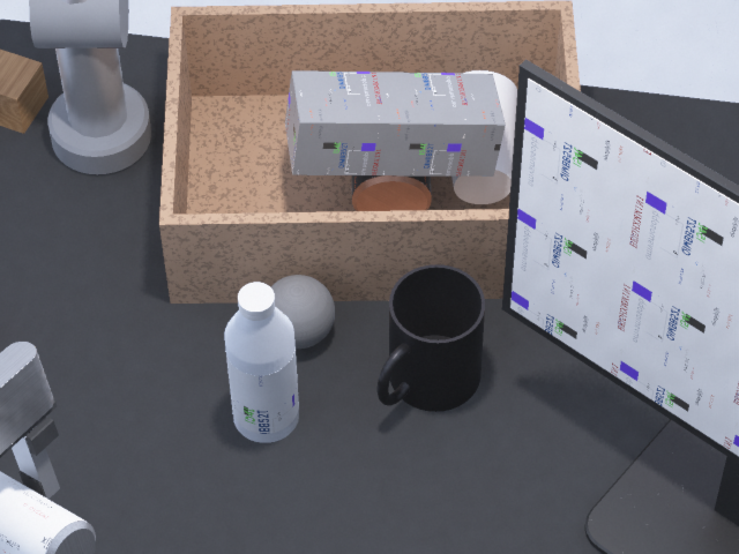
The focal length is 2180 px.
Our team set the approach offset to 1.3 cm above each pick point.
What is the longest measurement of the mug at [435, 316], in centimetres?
13 cm

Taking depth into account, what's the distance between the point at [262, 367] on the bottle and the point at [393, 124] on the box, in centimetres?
26 cm

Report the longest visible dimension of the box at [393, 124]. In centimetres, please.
20 cm

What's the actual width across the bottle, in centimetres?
6 cm

